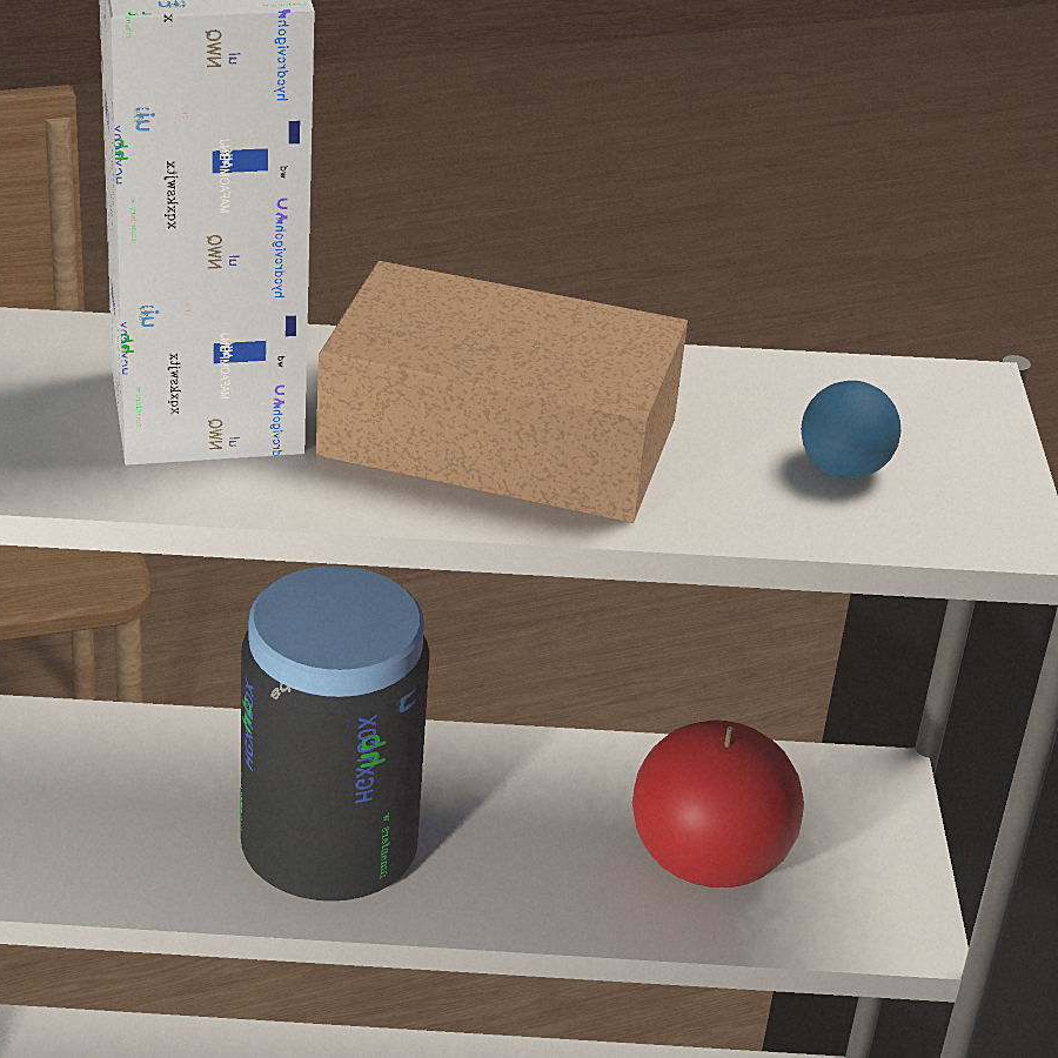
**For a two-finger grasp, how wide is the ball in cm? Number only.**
4

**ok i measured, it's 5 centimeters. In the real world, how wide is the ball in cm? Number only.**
5

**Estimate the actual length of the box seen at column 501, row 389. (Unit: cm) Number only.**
19

